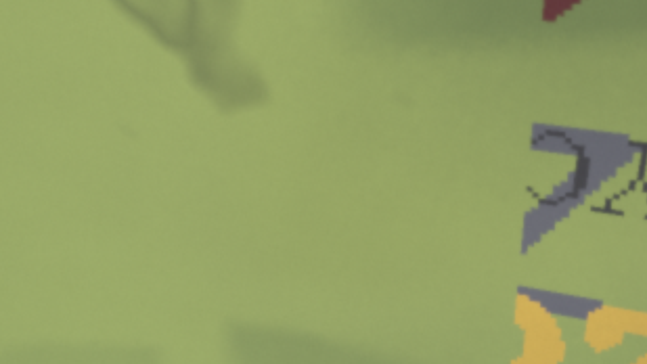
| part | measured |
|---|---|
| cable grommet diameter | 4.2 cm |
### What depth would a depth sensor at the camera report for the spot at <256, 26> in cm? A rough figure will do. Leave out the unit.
11

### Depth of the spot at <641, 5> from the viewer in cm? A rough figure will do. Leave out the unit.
10

